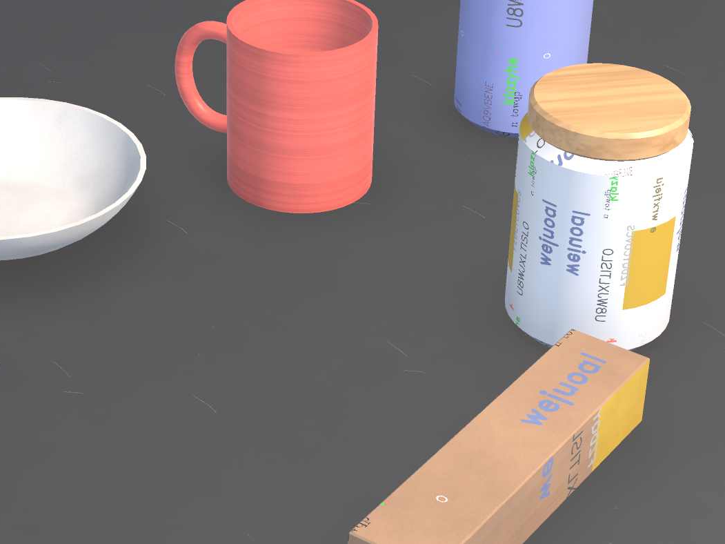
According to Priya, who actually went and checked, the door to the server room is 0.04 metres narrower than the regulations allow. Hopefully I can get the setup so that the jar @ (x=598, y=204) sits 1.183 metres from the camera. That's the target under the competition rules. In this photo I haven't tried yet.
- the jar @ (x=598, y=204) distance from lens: 0.94 metres
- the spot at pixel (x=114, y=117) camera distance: 1.189 metres
